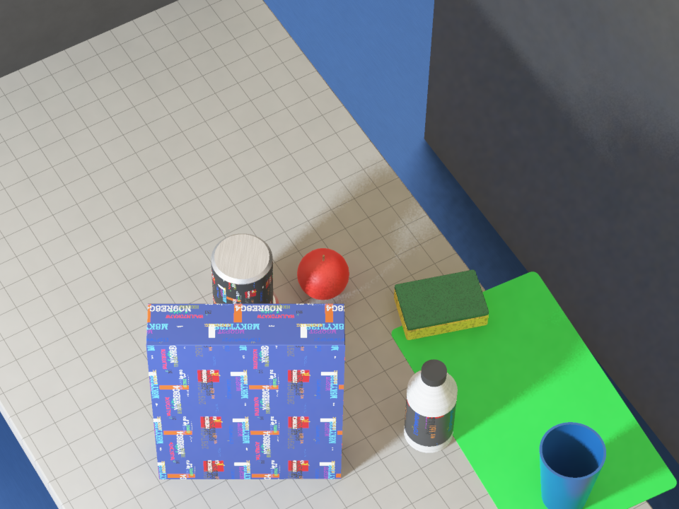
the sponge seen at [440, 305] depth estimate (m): 2.9
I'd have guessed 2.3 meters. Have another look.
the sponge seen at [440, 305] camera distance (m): 2.9
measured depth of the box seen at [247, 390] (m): 2.6
